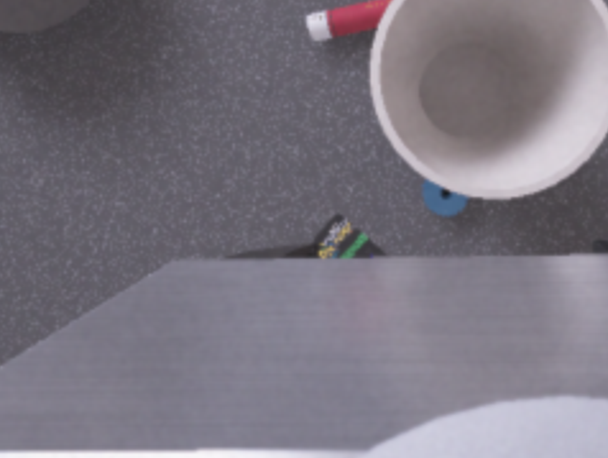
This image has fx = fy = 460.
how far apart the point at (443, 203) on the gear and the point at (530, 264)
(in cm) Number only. 16.8
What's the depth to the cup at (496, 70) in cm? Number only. 22.3
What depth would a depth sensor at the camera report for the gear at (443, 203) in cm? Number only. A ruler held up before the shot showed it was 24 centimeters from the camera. 24
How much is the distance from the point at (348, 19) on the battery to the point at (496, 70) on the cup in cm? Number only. 8.5
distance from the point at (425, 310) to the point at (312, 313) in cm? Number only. 1.7
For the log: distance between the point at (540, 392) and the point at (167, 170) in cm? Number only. 26.4
